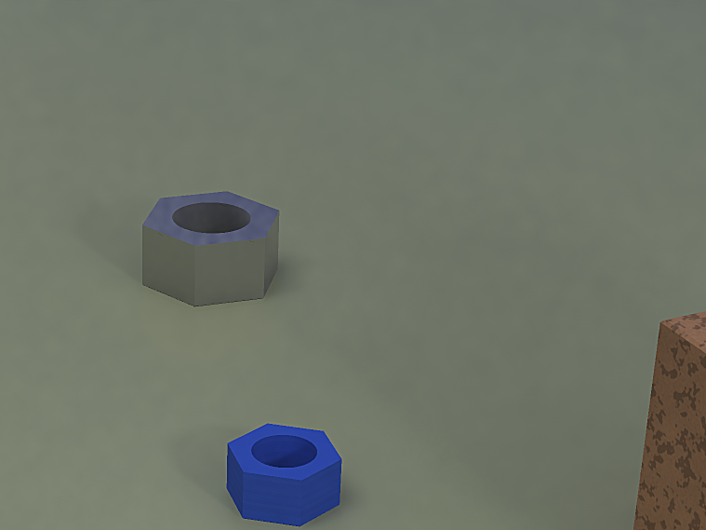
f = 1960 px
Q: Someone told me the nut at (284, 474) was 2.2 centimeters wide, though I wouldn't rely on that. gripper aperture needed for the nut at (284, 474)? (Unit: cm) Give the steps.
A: Depth ≈ 49.1 cm
Opposite edges: (227, 475), (340, 475)
Span in pixels = 340 − 227 = 113 px
Real span = depth × span in pixels ÷ focal length = 49.1 × 113 ÷ 1960 = 2.8 cm
